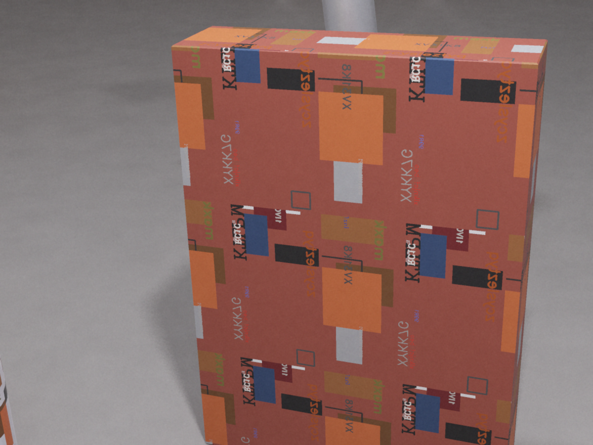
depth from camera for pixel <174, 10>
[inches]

84

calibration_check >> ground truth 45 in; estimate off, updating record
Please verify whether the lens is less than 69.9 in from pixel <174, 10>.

yep

